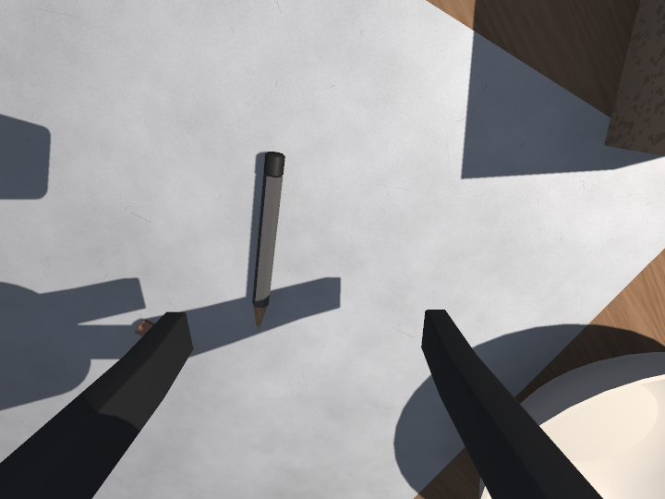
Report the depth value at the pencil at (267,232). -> 17.4 cm
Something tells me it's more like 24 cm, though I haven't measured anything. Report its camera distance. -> 17.4 cm
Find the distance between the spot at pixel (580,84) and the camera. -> 15.2 cm
